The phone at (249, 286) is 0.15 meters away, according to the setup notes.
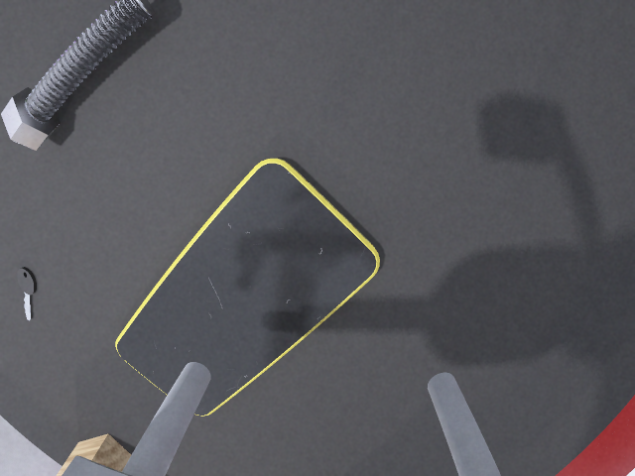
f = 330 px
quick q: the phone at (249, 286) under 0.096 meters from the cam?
No

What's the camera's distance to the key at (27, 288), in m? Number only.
0.158

